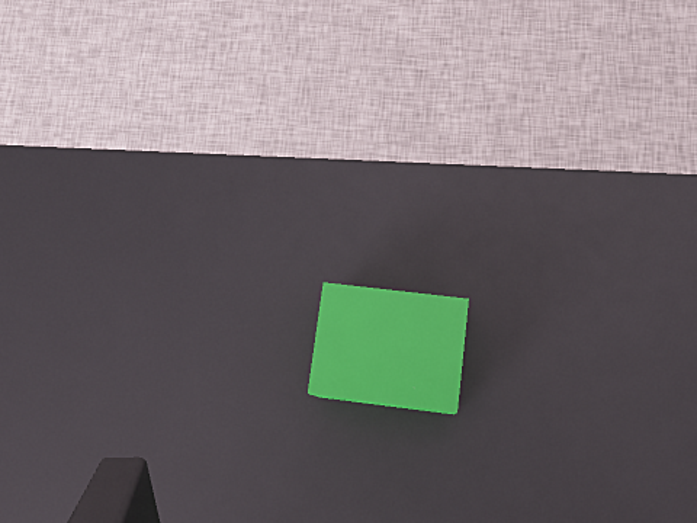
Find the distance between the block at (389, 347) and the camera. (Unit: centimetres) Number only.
29.7

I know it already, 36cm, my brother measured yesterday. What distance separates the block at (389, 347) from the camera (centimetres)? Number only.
36

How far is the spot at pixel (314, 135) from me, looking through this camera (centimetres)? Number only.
163.1

